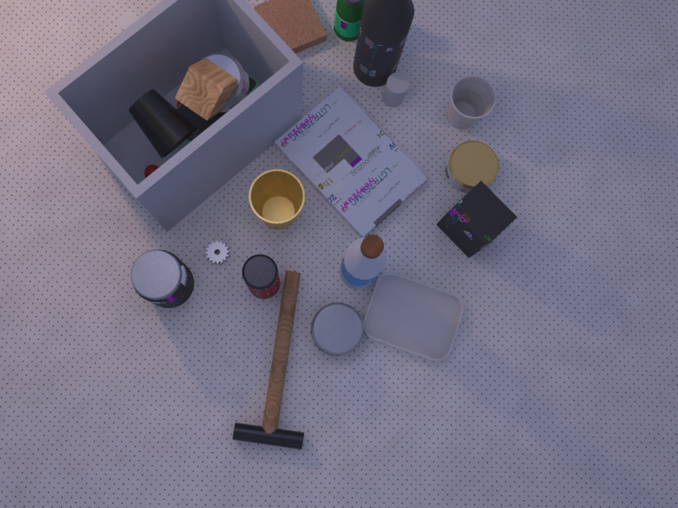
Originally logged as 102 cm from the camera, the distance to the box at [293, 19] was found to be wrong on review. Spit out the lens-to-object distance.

approximately 117.3 cm

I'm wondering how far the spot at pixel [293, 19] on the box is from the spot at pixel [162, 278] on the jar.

approximately 51.4 cm

